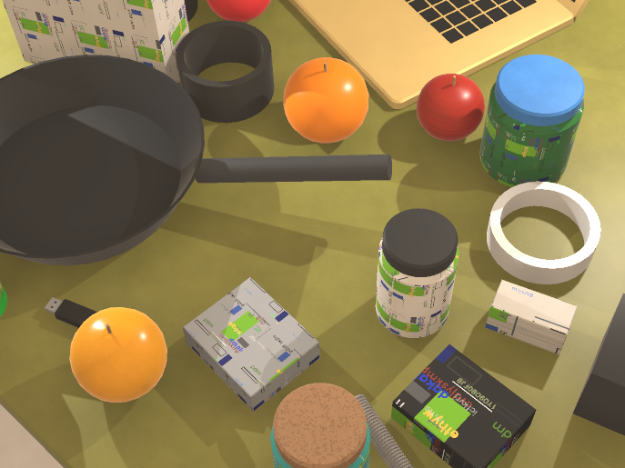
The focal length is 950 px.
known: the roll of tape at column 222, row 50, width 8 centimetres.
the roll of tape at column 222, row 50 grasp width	8 centimetres
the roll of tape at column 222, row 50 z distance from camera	87 centimetres
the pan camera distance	81 centimetres
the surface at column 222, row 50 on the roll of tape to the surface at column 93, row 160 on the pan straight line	16 centimetres
